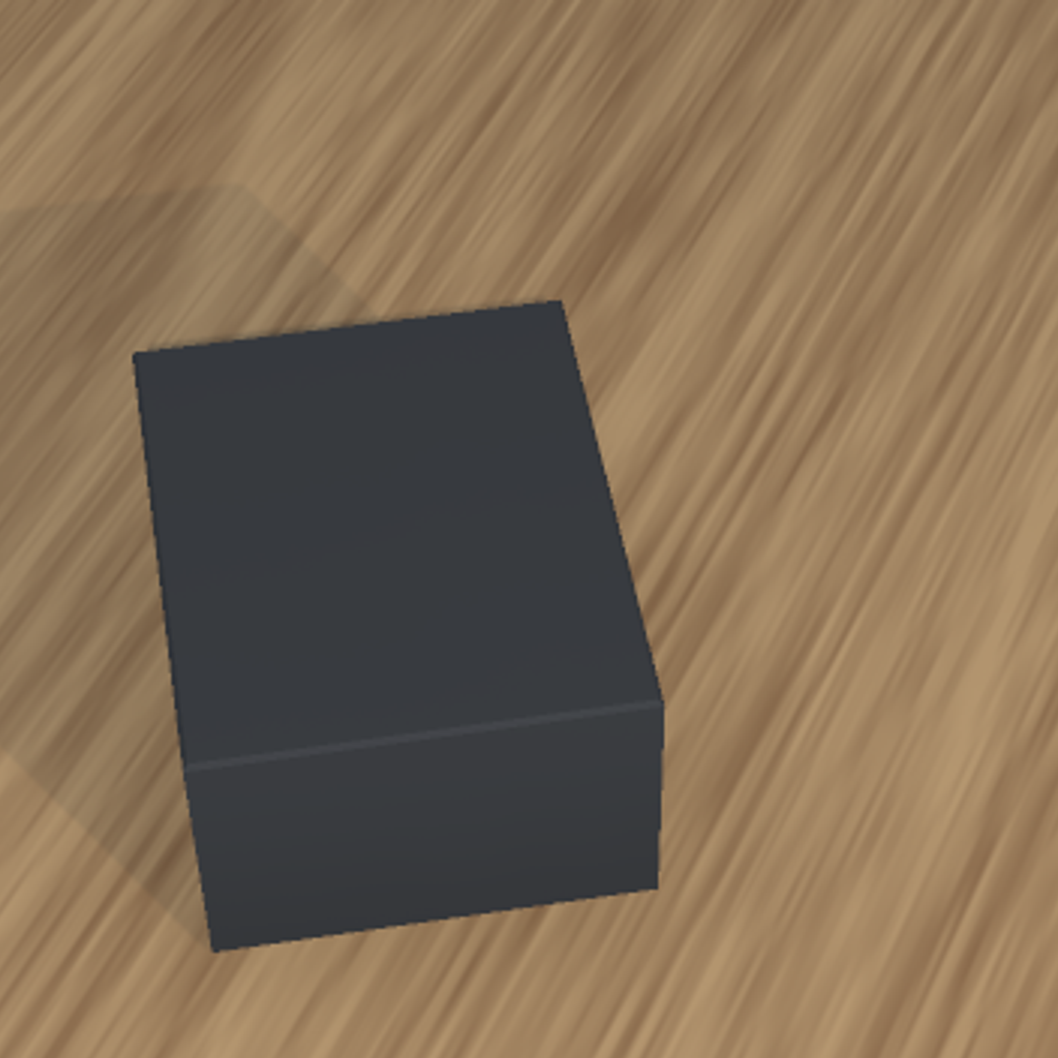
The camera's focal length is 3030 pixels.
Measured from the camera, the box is 0.443 metres away.
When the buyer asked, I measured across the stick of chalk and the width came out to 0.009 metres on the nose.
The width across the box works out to 0.069 metres.
